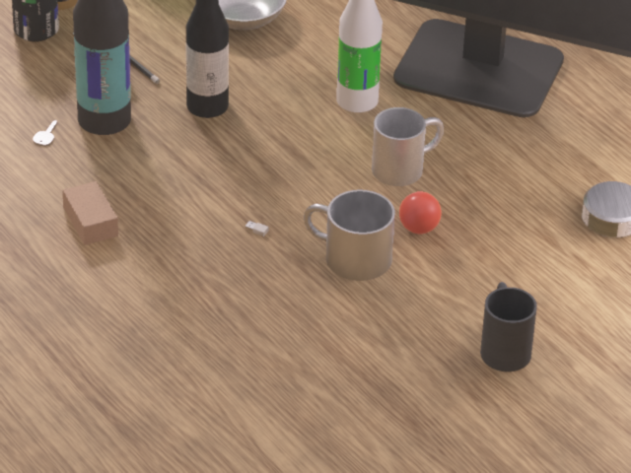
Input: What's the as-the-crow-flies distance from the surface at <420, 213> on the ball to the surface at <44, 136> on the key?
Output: approx. 0.56 m
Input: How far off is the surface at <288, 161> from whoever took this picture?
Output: approx. 3.62 m
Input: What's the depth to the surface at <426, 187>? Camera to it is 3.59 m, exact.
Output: 3.59 m
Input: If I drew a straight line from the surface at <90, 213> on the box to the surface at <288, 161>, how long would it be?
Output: approx. 0.31 m
